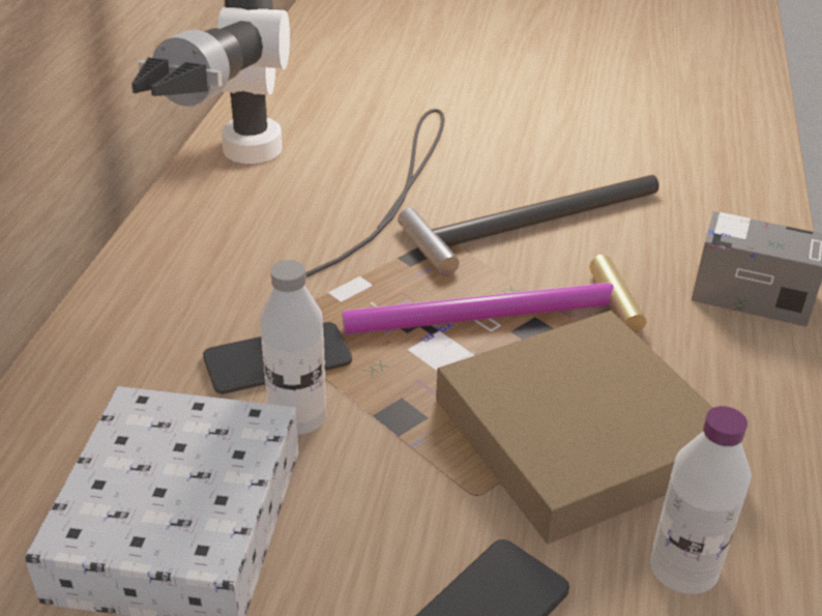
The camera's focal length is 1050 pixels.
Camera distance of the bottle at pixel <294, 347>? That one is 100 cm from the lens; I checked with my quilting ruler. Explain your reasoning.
Depth ≈ 100.0 cm (from the question)
There's nothing to calculate: the depth is 100.0 cm.
